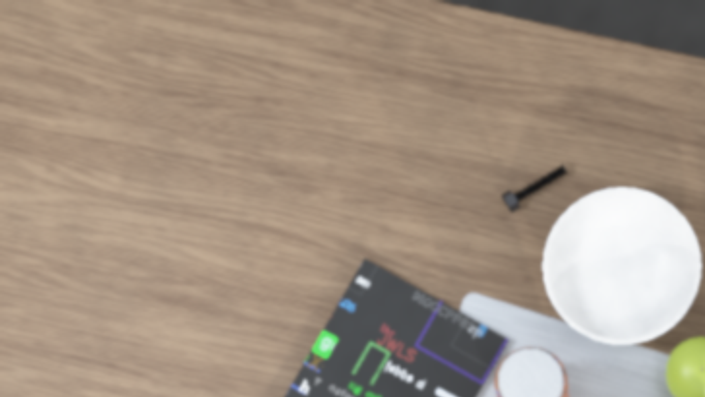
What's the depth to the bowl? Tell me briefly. In camera coordinates, the bowl has a depth of 4.86 m.
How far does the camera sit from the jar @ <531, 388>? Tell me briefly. In camera coordinates, the jar @ <531, 388> has a depth of 4.7 m.
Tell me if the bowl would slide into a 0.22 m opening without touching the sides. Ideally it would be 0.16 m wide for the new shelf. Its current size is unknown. yes
